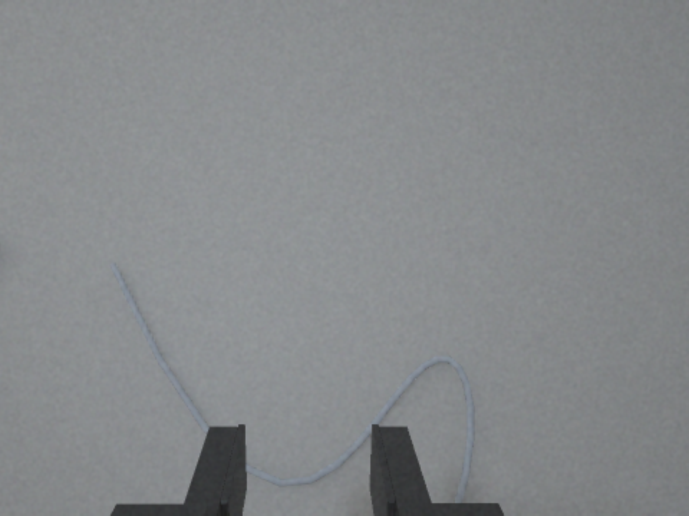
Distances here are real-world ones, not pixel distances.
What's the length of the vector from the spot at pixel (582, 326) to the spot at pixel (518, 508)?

9.9cm

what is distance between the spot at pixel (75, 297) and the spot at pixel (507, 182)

26cm

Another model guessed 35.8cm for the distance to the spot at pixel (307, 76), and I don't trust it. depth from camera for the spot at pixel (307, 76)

35cm

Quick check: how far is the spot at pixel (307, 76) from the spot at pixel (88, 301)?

19.5cm

